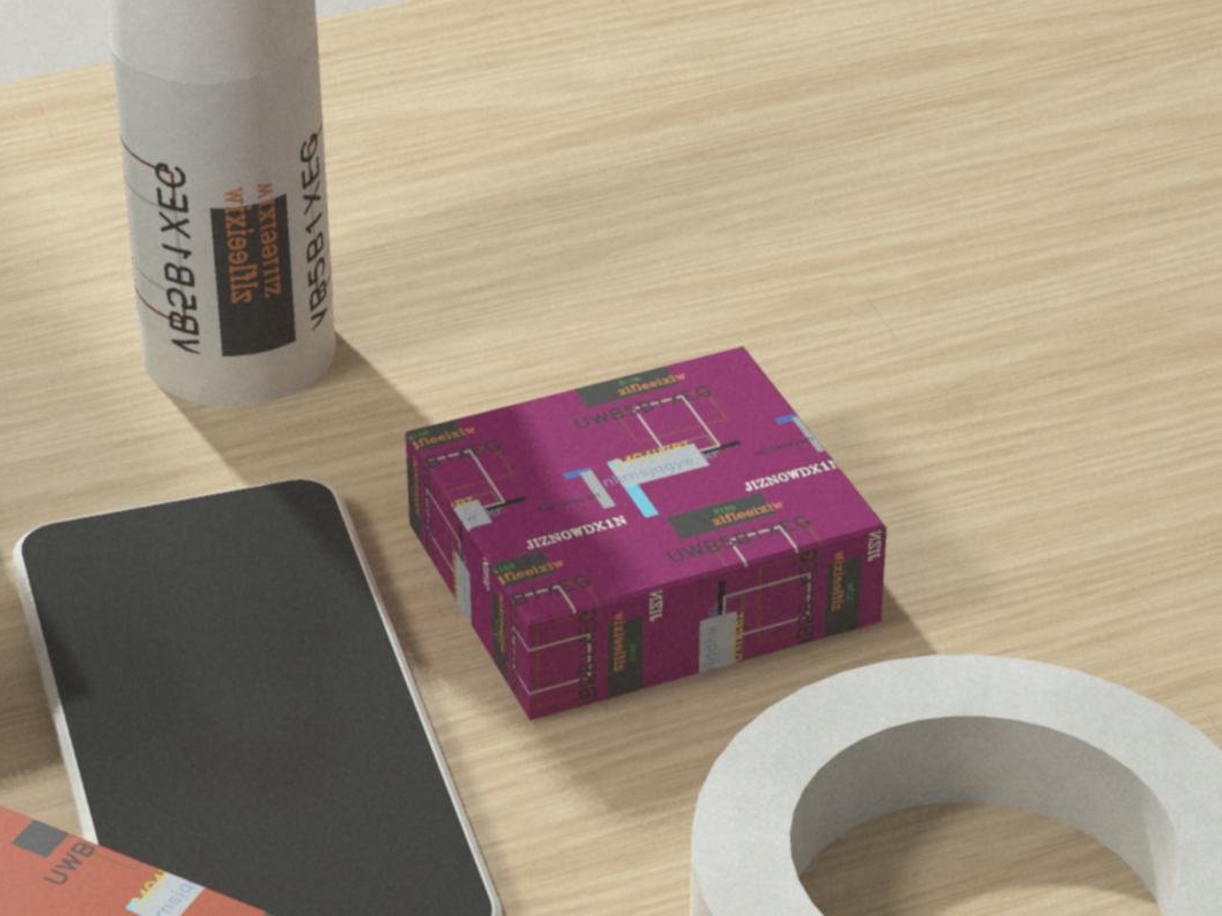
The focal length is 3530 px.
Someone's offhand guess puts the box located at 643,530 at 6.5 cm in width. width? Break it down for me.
Distance ≈ 78.2 cm
Endpoints: (445, 582), (841, 471)
Size in the image = sqrt((841 - 445)^2 + (582 - 471)^2) = 411 px
Actual size = distance * size in the image / focal length = 78.2 * 411 / 3530 = 9.1 cm
